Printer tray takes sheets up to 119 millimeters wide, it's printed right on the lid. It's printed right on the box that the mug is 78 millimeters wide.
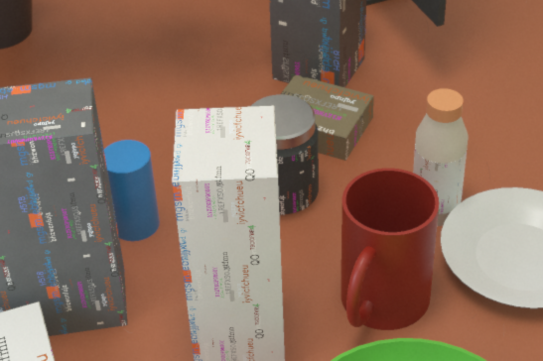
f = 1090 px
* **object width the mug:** 78 millimeters
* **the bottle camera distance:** 992 millimeters
